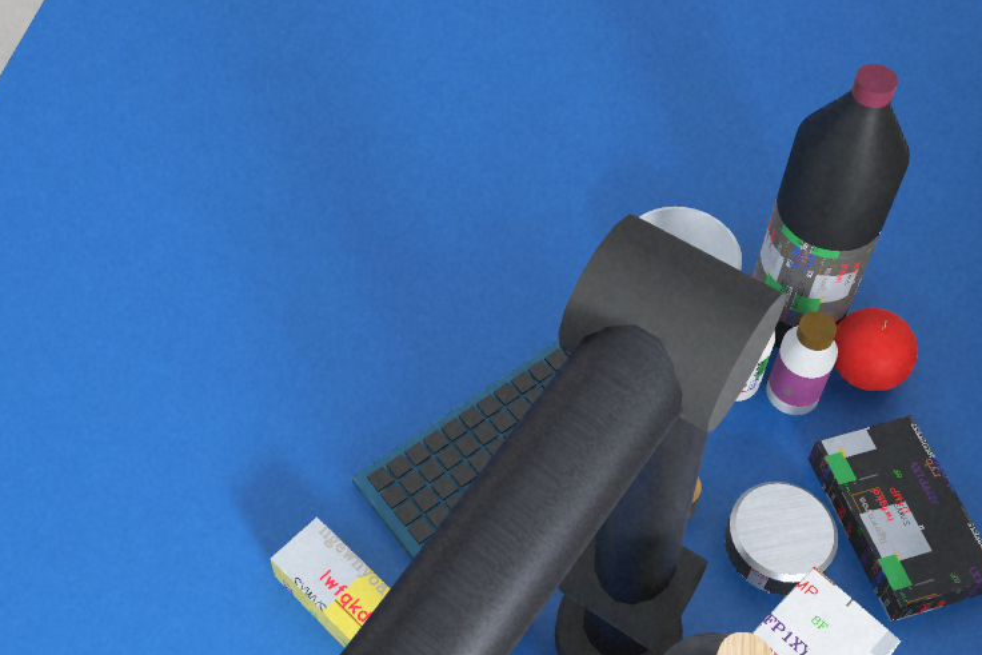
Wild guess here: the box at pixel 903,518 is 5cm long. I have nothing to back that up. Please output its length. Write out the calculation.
Distance ≈ 107.8 cm
Edges: (861, 429), (949, 603)
Apparent span = √((949 − 861)² + (603 − 429)²) = 195 px
Focal length ≈ 1350 px
Physical span = distance × apparent span ÷ focal length = 107.8 × 195 ÷ 1350 = 15.6 cm
